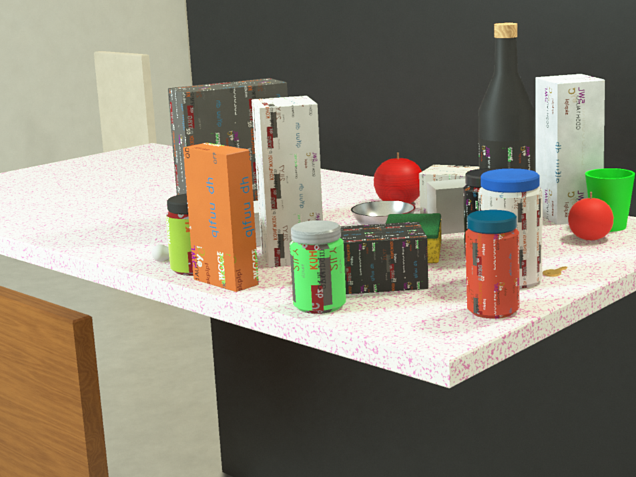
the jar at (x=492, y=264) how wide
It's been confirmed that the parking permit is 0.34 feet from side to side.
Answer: 0.2 feet
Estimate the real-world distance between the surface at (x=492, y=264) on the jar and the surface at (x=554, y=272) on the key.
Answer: 0.6 feet
